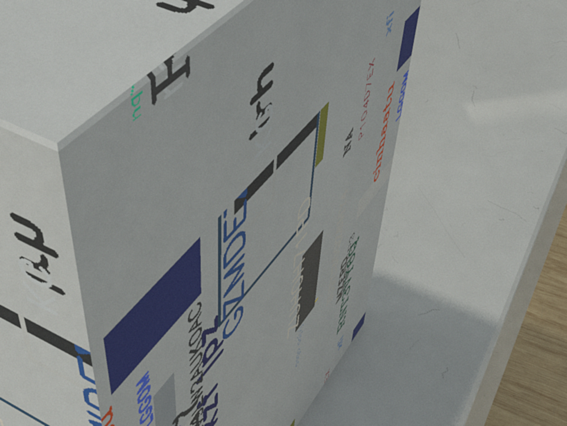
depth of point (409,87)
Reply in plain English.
The distance between the lens and point (409,87) is 51.8 cm.
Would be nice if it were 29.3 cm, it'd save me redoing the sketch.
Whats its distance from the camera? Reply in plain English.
The distance from the camera to point (409,87) is 51.8 cm.
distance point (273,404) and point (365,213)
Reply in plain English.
The straight-line distance between point (273,404) and point (365,213) is 7.5 cm.
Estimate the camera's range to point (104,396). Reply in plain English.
Measured from the camera, point (104,396) is 17.3 cm away.
